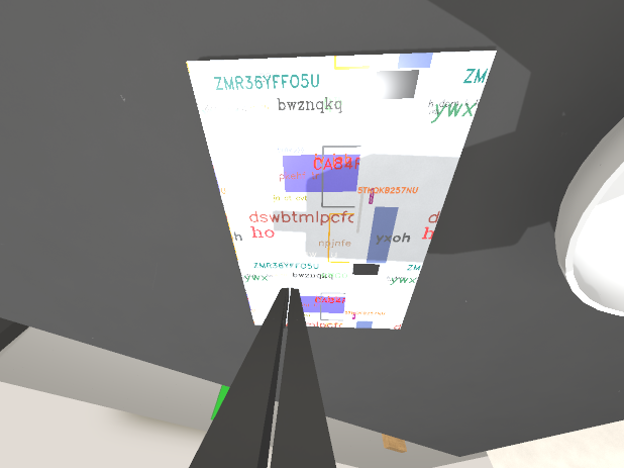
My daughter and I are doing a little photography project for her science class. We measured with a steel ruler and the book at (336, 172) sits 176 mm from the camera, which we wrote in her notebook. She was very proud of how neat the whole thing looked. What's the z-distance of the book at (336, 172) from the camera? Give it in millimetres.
176 mm.
